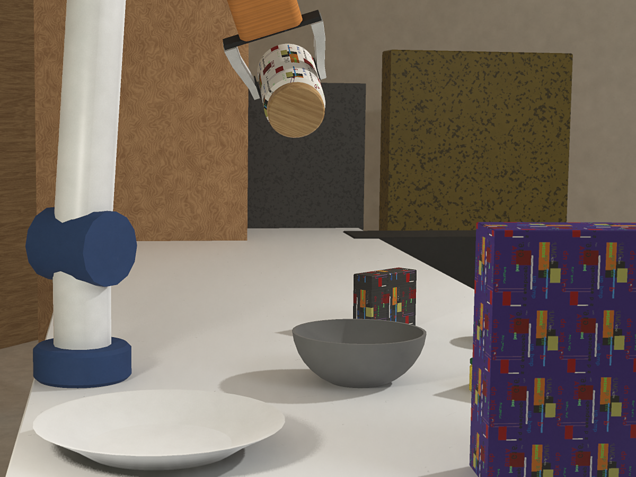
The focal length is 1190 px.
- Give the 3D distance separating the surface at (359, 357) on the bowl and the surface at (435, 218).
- Roughly 2613 millimetres in a straight line.
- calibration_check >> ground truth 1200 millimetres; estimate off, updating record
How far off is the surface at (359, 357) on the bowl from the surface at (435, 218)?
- From what you told me, 1200 millimetres.
